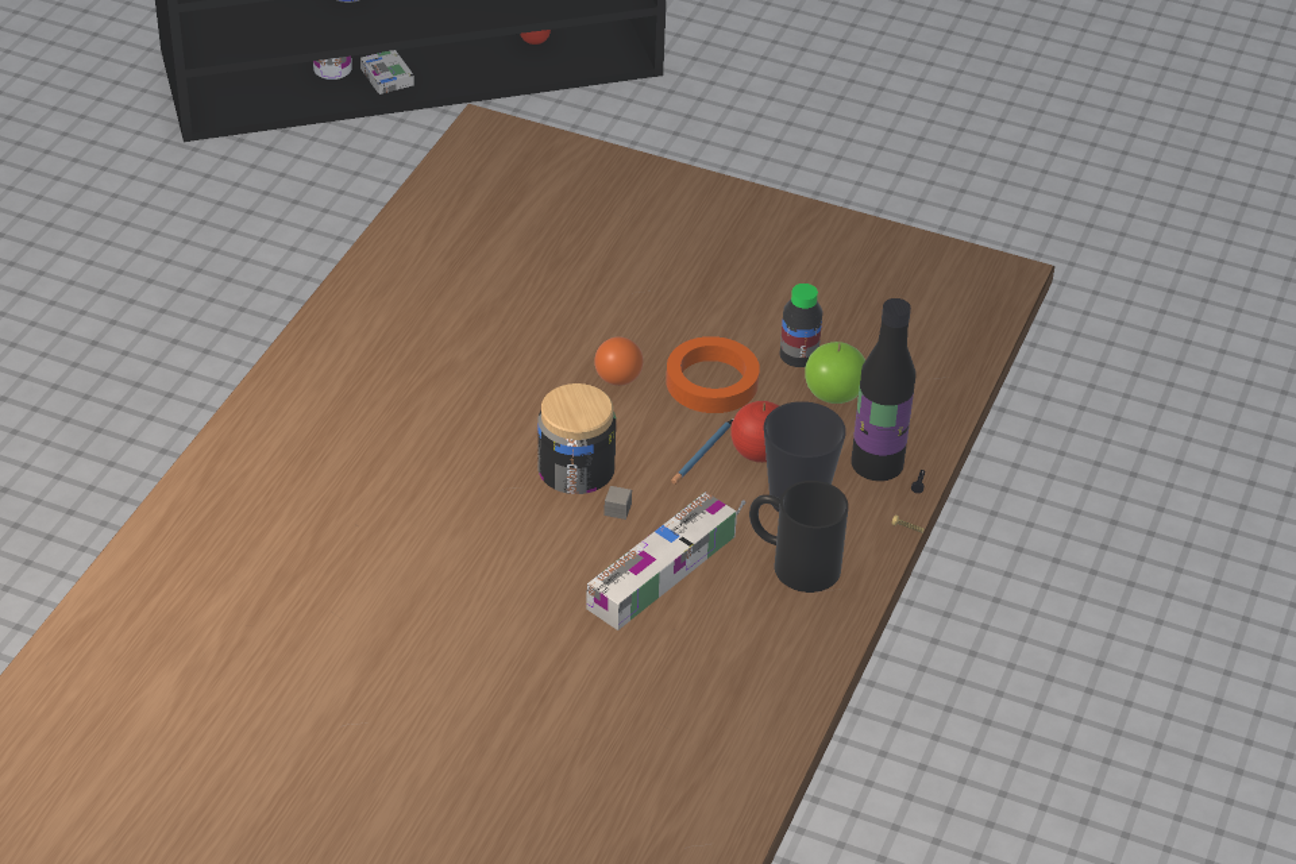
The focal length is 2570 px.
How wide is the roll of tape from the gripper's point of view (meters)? 0.11
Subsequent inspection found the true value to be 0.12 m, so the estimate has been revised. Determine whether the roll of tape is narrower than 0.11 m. No
